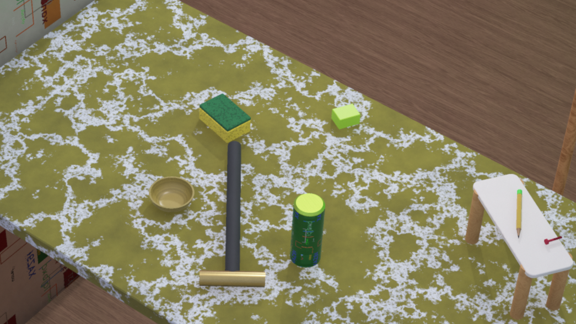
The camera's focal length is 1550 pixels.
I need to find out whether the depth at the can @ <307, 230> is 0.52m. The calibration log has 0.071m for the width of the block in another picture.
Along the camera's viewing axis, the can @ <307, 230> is 2.58m out.
